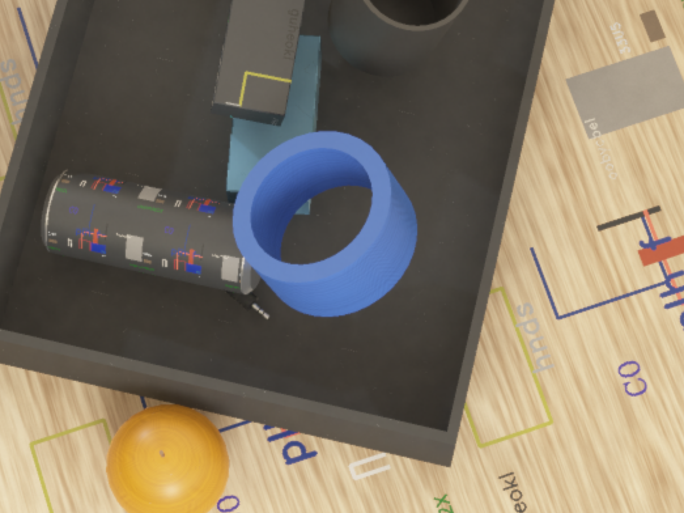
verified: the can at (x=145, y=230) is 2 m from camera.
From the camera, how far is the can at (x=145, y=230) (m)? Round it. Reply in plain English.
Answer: 2 m.
